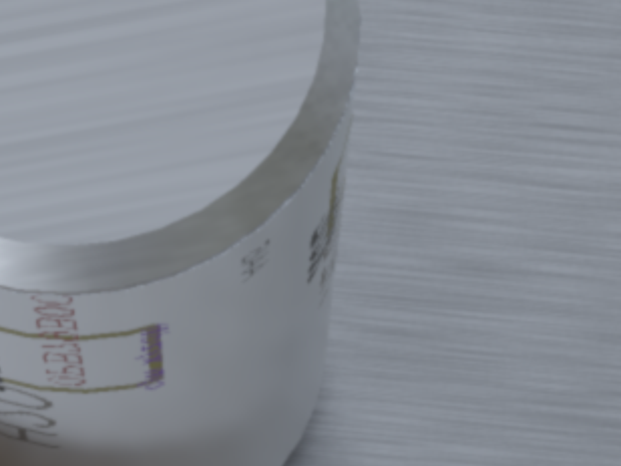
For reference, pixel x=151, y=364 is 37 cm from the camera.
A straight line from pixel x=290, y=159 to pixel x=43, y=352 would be 4.5 cm long.
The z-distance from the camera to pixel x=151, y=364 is 37 cm.
